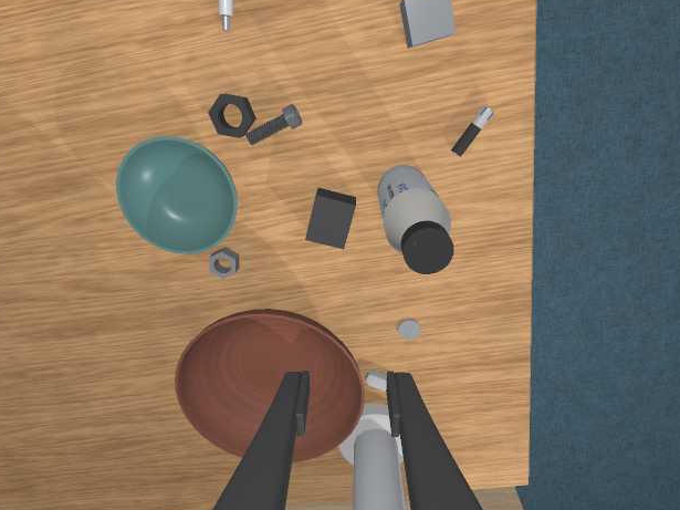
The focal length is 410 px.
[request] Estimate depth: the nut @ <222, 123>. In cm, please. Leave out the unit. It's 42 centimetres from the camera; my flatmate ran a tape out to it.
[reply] 42
